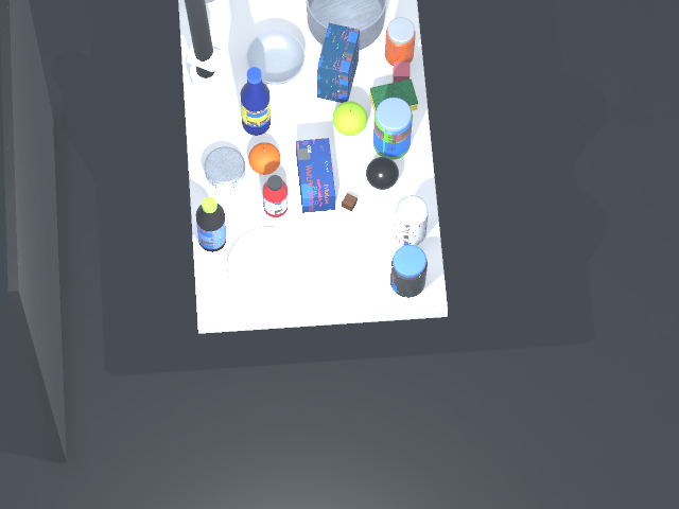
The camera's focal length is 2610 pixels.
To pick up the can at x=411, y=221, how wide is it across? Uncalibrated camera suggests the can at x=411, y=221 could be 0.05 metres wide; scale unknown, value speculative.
about 0.06 metres

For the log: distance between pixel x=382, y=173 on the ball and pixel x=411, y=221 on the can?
about 0.15 metres

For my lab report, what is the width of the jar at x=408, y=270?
about 0.07 metres

